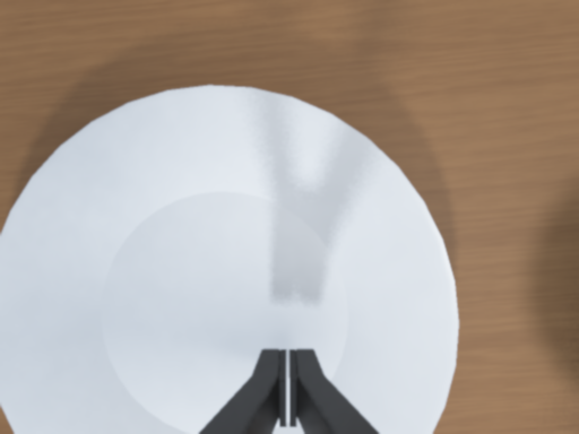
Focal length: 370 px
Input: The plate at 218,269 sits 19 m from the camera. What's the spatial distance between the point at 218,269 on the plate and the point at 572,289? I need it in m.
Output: Around 0.158 m.
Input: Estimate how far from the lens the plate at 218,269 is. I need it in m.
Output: About 0.167 m, going by the photo. Is 19 m a typo?
